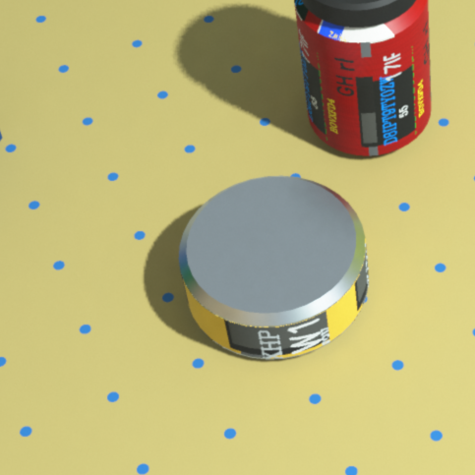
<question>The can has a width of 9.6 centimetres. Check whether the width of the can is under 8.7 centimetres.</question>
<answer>No</answer>
